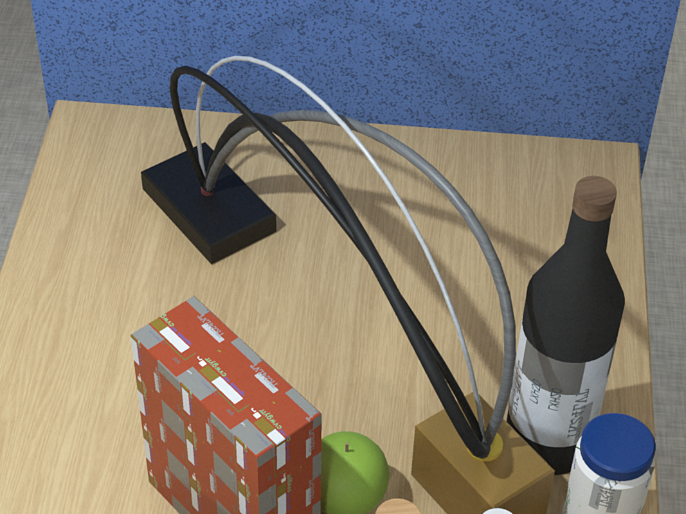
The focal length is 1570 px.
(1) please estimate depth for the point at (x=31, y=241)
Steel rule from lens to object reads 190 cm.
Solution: In camera coordinates, the point at (x=31, y=241) has a depth of 190 cm.
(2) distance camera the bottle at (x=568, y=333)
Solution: The bottle at (x=568, y=333) is at a depth of 150.9 cm.
